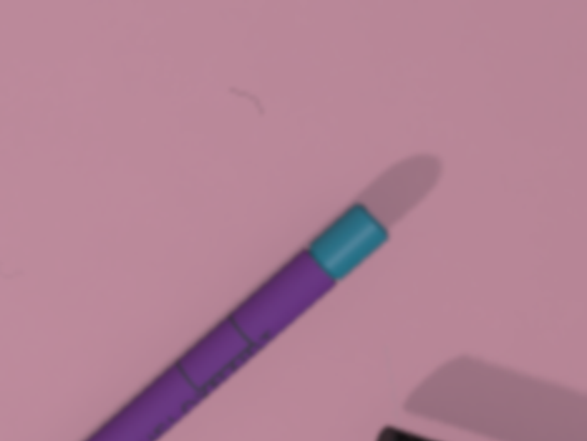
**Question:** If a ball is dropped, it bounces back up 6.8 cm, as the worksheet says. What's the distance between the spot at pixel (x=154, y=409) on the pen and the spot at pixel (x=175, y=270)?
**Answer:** Roughly 2.5 cm in a straight line.

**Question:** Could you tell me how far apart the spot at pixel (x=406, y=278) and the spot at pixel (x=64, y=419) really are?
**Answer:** Around 6.9 cm.

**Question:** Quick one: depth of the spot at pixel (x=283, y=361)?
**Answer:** 18.7 cm.

